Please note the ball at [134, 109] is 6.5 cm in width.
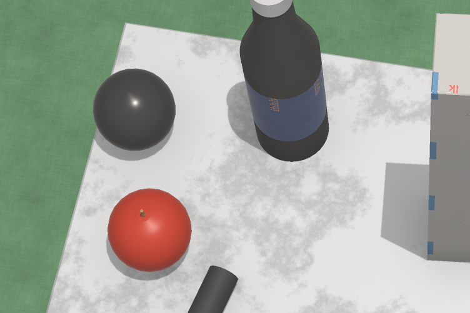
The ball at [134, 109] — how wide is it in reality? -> 6.5 cm
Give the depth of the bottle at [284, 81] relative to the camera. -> 118.6 cm
